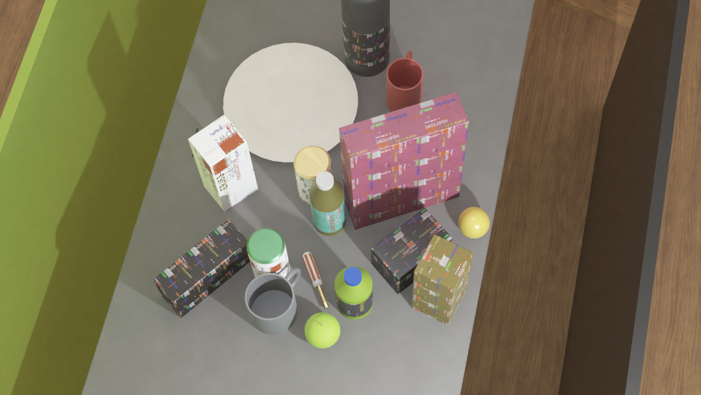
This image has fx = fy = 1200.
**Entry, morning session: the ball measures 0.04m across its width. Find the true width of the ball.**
0.04m

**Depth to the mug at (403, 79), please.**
1.67m

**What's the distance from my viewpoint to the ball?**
1.56m

